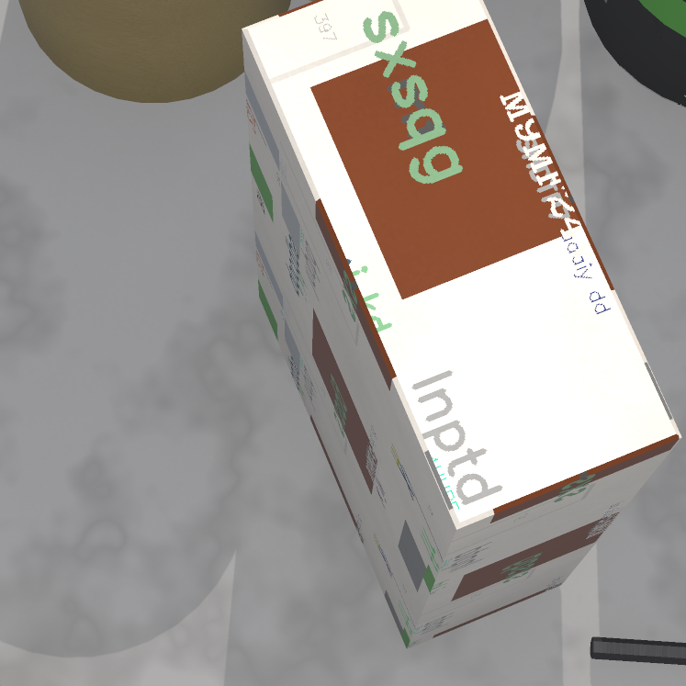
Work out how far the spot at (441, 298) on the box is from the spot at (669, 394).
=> Close to 190 millimeters.
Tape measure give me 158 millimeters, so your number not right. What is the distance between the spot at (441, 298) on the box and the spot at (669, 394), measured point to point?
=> 158 millimeters
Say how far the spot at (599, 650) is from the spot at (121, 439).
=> Straight line: 101 millimeters.
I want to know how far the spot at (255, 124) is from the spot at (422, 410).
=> Straight line: 64 millimeters.
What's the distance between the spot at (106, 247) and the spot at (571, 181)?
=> I get 95 millimeters.
